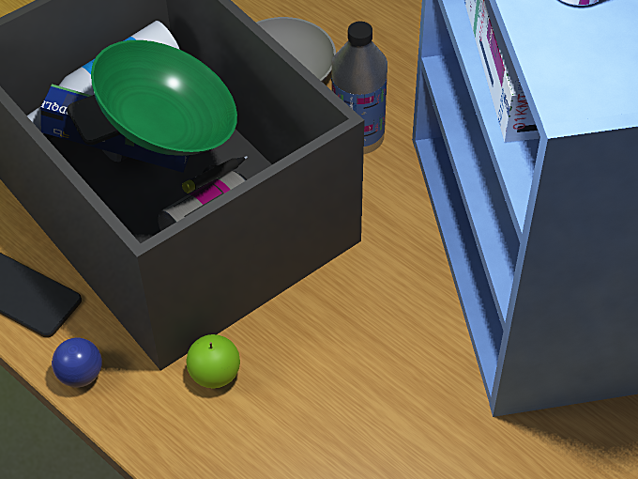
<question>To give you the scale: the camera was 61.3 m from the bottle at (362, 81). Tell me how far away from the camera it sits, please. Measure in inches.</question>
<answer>61.3 m can't be right. It looks like about 61.3 inches.</answer>
